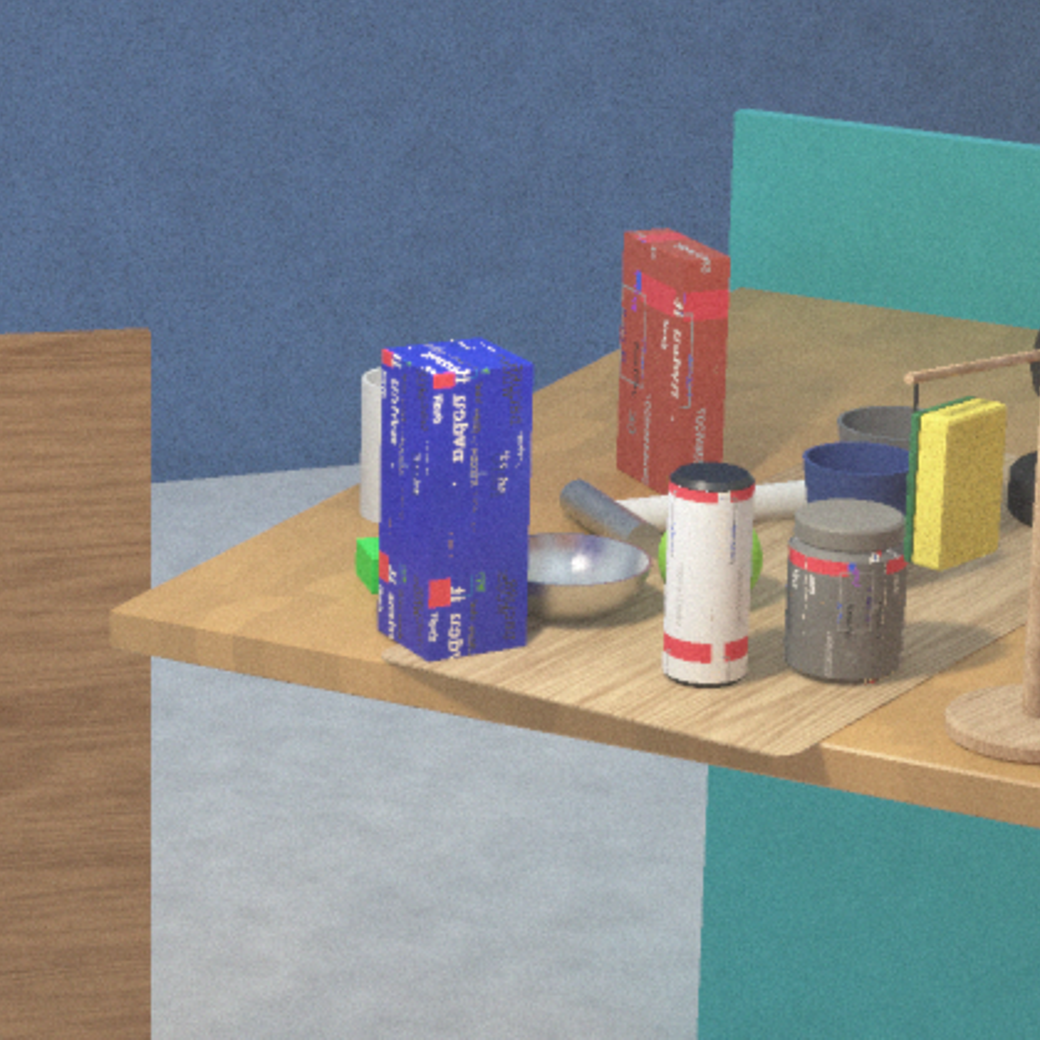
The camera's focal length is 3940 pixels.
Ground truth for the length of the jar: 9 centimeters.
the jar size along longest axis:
9 centimeters
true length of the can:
11 centimeters
